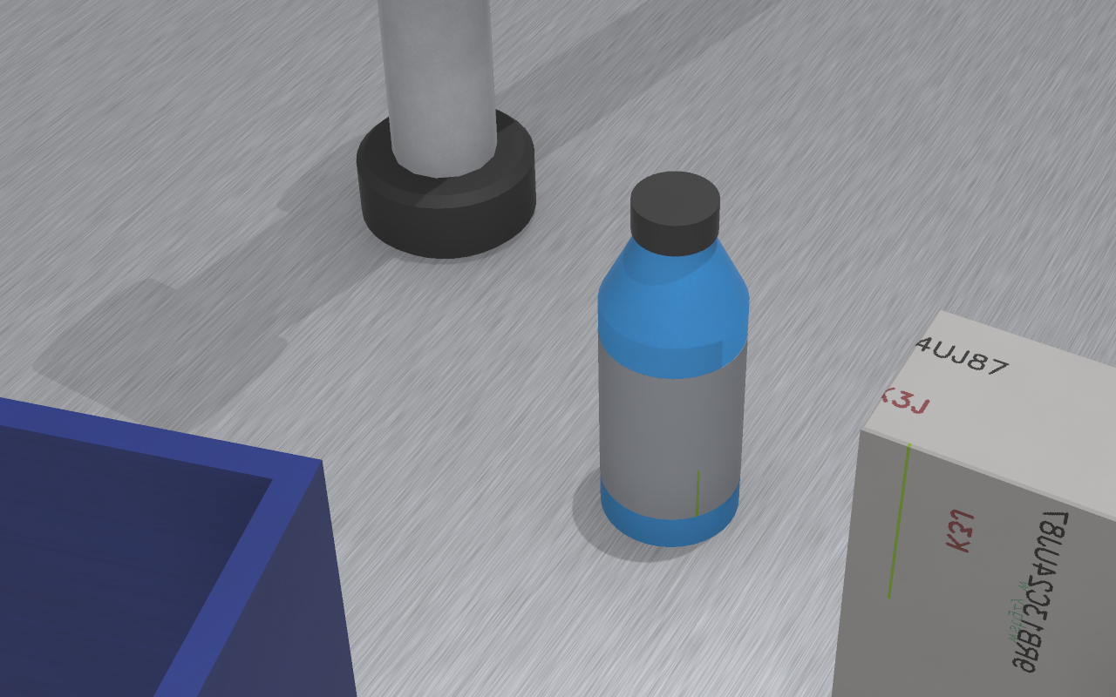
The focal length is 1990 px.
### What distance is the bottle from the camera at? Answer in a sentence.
The camera depth at the bottle is 68 cm.

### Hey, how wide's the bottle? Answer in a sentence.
The bottle has a width of 5.2 cm.

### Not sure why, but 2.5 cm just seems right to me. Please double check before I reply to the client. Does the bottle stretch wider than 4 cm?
yes

